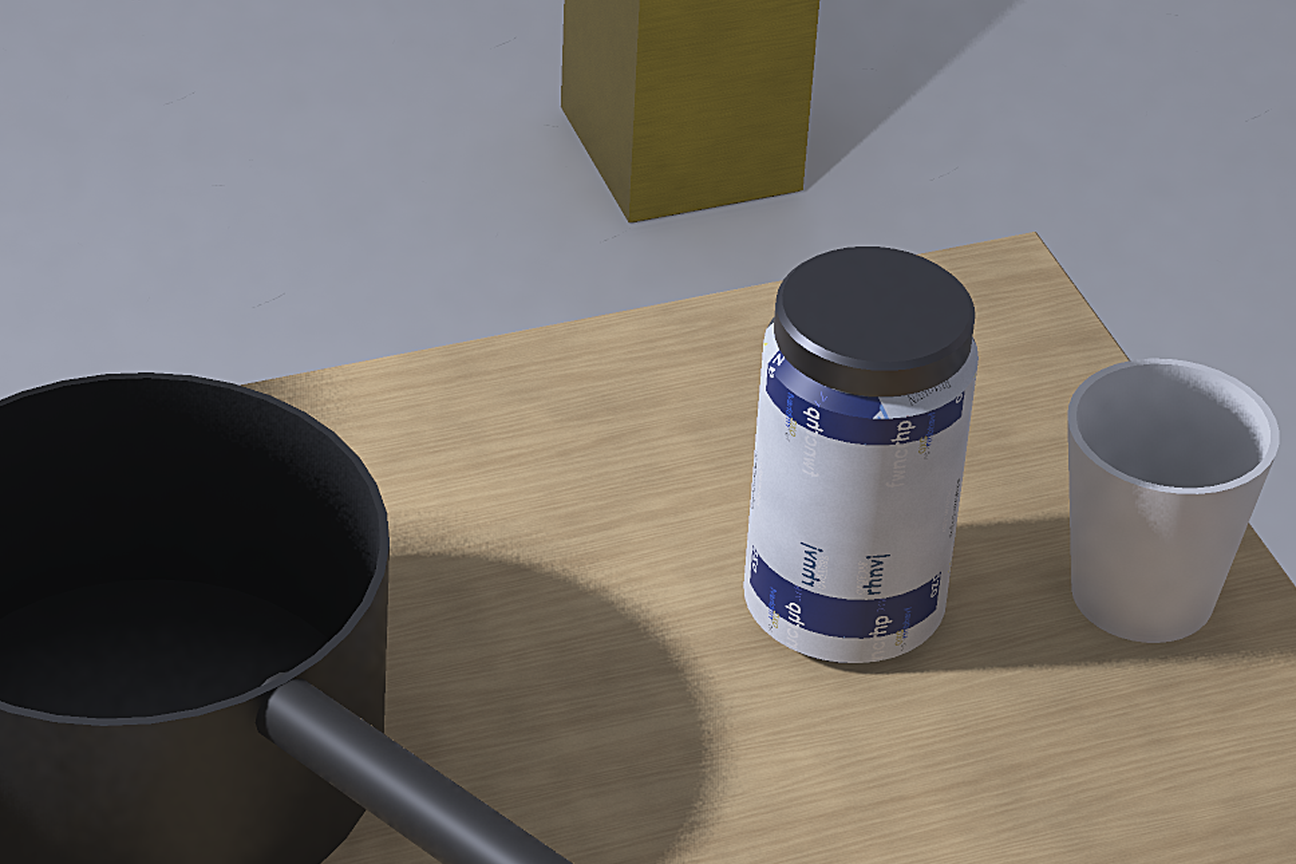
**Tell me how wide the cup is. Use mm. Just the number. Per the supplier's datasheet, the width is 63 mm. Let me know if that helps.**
63

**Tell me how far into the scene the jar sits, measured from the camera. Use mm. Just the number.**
1163

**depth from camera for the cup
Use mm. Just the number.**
1199

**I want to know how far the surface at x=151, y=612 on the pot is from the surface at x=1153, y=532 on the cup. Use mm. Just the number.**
349

